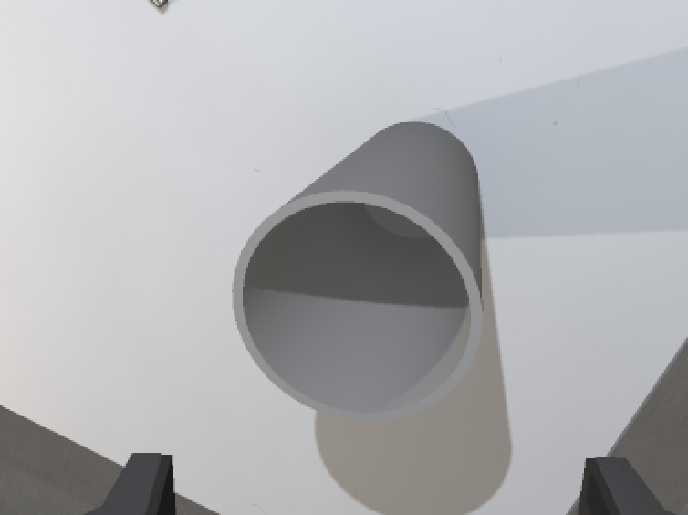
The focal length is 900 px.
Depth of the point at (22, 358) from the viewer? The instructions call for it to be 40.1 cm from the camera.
41.8 cm
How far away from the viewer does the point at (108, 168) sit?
36.9 cm
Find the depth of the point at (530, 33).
31.2 cm
